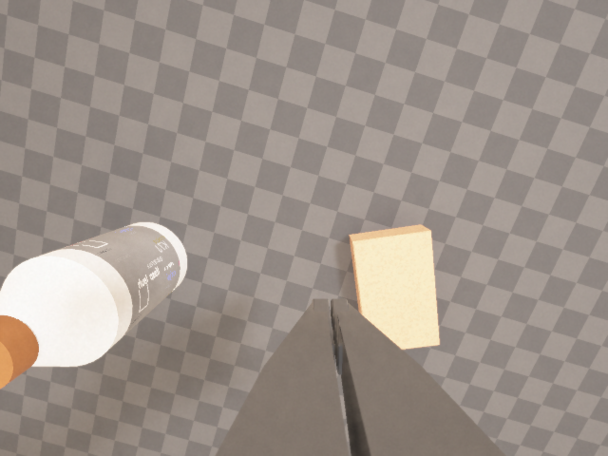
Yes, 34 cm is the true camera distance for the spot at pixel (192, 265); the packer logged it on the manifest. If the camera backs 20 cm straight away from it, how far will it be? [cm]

54 cm

